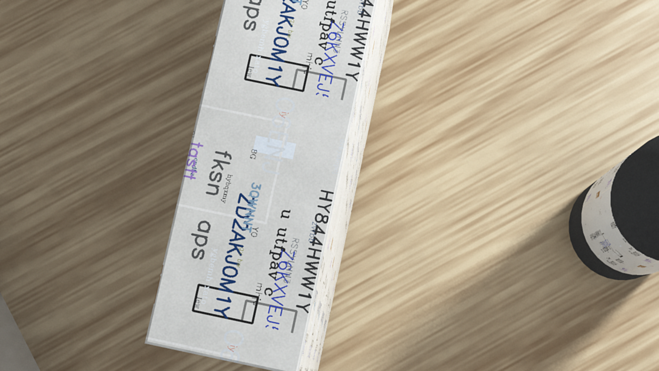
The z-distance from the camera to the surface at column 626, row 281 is 72.3 centimetres.
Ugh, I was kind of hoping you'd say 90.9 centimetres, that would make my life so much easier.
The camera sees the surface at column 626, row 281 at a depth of 72.3 centimetres.
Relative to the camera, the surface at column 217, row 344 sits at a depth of 41.2 centimetres.
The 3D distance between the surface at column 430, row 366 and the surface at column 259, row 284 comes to 32 centimetres.
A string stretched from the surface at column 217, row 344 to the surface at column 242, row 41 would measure 10.2 centimetres.
